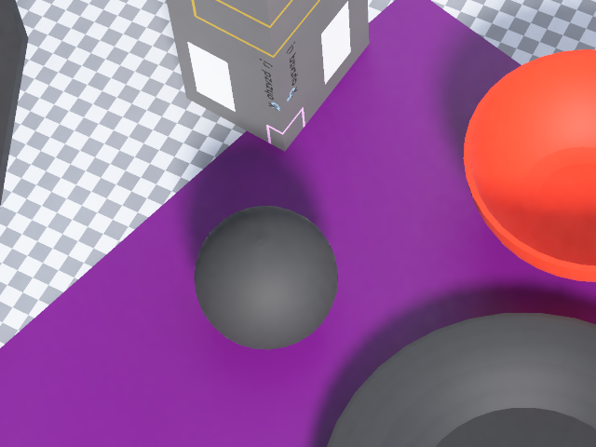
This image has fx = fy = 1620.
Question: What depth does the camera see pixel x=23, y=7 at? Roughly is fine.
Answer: Depth: 88 cm.

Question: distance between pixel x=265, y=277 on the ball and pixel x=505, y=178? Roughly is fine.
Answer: roughly 15 cm

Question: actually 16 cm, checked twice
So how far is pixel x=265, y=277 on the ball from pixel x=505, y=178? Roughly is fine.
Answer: I get 16 cm.

